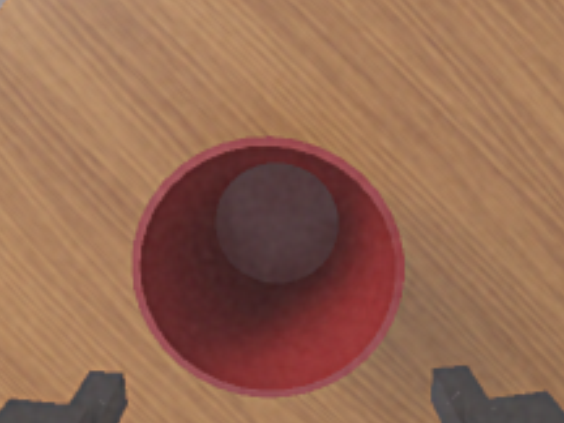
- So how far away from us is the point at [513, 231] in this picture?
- 284 mm
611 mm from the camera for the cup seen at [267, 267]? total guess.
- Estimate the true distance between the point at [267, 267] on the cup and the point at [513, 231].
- 122 mm
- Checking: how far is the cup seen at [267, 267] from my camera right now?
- 287 mm
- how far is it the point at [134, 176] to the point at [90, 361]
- 104 mm
